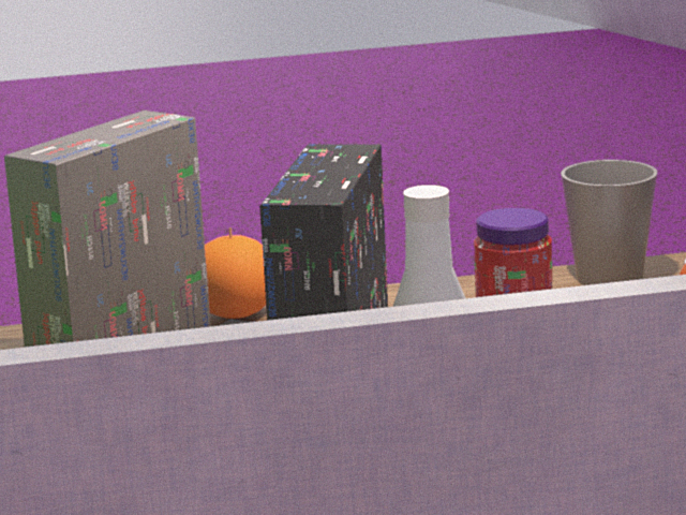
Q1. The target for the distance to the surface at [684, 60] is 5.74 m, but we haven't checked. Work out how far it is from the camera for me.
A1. 5.65 m

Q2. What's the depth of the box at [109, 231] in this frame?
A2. 1.54 m

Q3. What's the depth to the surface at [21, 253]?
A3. 1.53 m

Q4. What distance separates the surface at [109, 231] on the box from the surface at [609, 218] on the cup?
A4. 0.47 m

